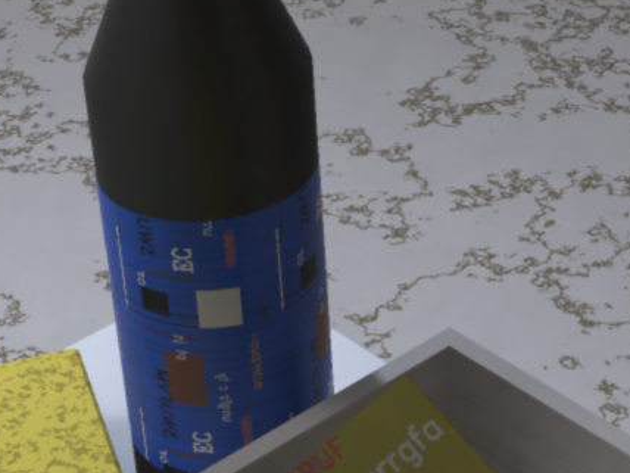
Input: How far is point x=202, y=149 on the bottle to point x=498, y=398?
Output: Roughly 14.6 cm.
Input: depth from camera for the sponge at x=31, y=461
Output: Roughly 69.8 cm.
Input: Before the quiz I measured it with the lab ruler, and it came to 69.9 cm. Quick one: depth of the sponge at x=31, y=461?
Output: 69.9 cm.
